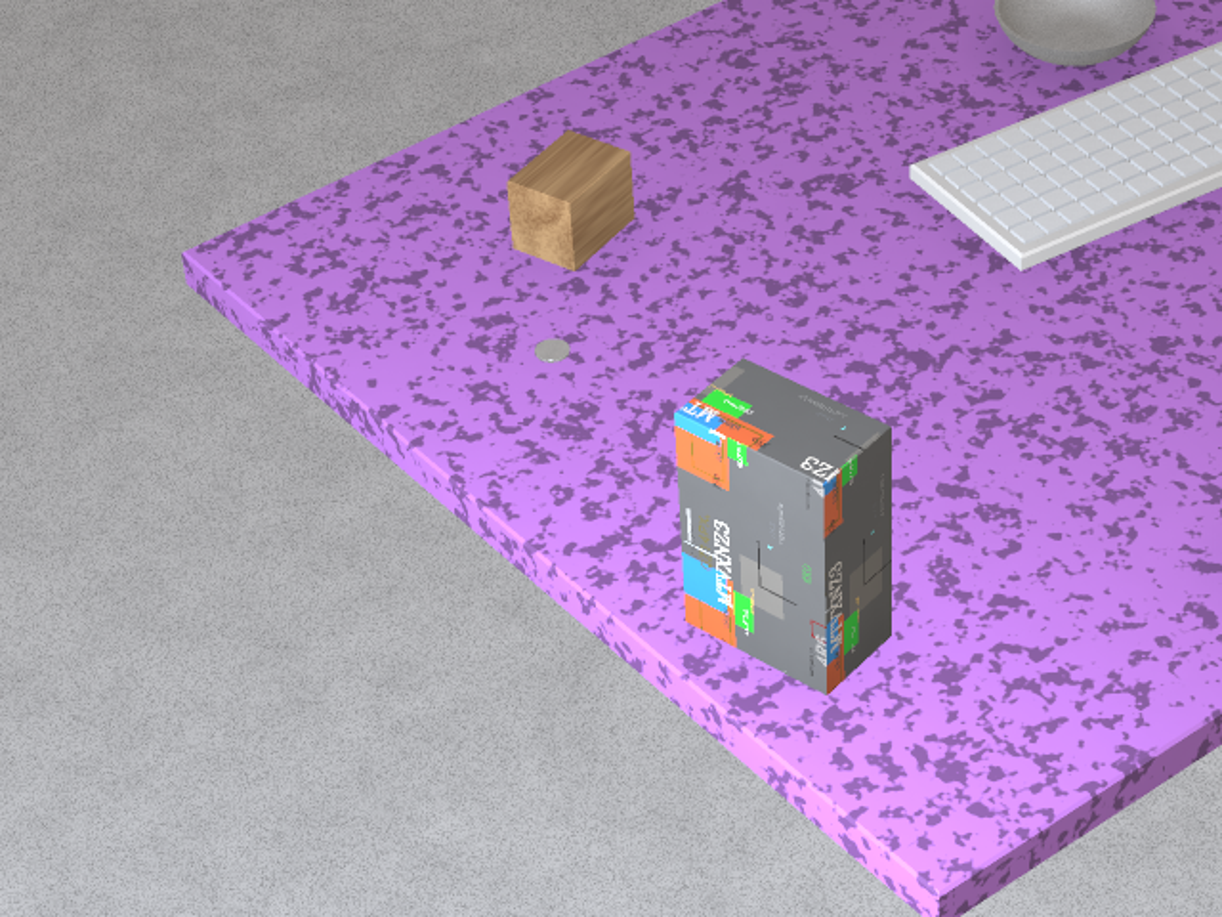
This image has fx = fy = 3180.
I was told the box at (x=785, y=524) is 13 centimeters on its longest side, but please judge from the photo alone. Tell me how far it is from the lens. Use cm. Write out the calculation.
Physical size ~ 17.4 cm
Endpoints: (782, 377), (782, 671)
Size in pixels = 671 - 377 = 294 px
Distance from the camera = focal length * physical size / size in pixels = 3180 * 17.4 / 294 = 188.2 cm
